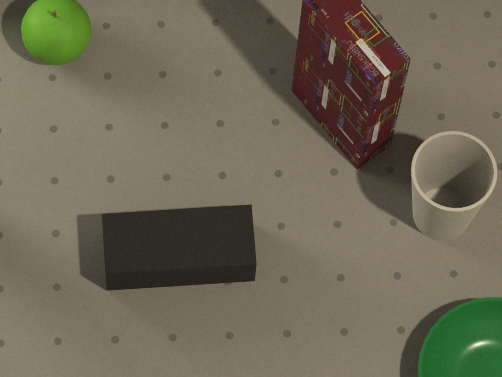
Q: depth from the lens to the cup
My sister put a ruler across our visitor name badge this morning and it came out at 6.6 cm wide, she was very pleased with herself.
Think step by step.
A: Physical size ≈ 6.9 cm
Opposite edges: (412, 159), (480, 207)
Size in the image = √((480 − 412)² + (207 − 159)²) = 83 px
Focal length ≈ 2480 px
Distance from the camera = focal length × physical size ÷ size in the image = 2480 × 6.9 ÷ 83 = 206.2 cm
